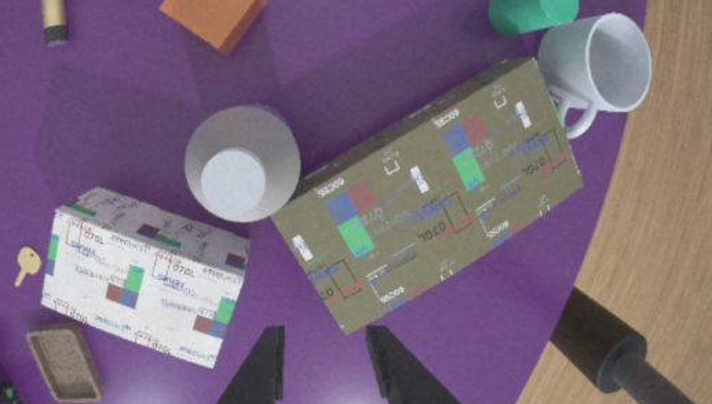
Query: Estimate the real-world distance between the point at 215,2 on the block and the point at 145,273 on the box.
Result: roughly 201 millimeters
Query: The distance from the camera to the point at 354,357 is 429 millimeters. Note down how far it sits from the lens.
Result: It's 429 millimeters, as stated.
